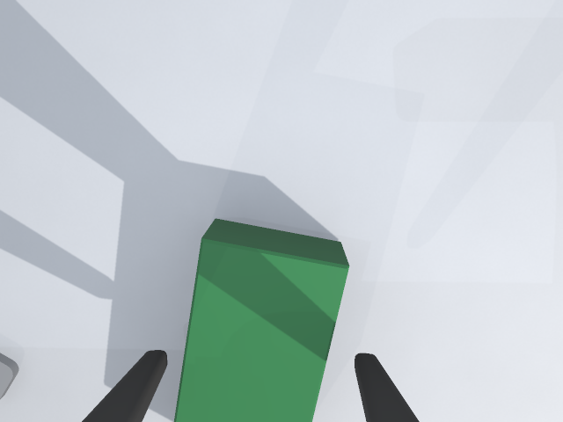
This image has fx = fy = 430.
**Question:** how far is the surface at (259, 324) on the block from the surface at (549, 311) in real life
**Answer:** Just about 4.2 inches.

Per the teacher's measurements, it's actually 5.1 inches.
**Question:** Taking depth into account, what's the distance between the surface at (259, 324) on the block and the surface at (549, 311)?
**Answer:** I'll go with the given 5.1 inches.

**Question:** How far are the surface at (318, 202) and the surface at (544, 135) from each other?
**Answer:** I get 3.7 inches.

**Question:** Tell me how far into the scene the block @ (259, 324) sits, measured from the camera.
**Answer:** It's 6.4 inches away.

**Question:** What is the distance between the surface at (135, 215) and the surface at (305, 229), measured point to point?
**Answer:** 2.9 inches

